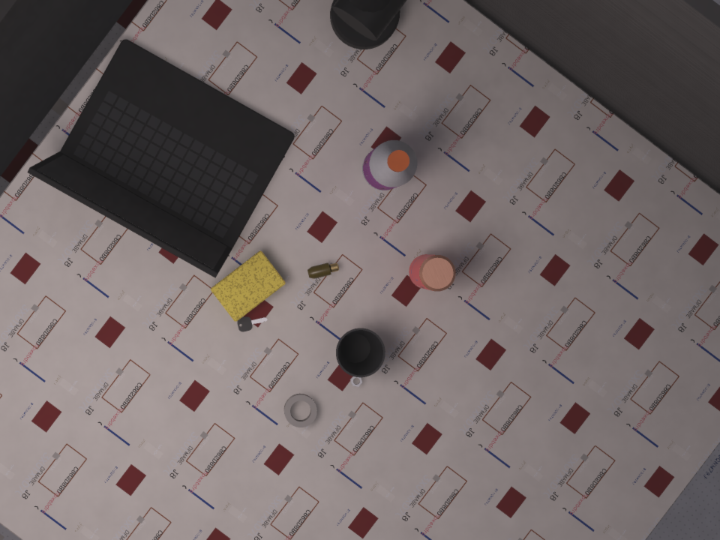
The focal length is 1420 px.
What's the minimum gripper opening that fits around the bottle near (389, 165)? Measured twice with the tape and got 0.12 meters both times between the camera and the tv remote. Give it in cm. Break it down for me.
Depth ≈ 202.4 cm
Endpoints: (379, 145), (399, 185)
Apparent size = √((399 - 379)² + (185 - 145)²) = 45 px
Actual size = depth · apparent size / focal length = 202.4 · 45 / 1420 = 6.4 cm
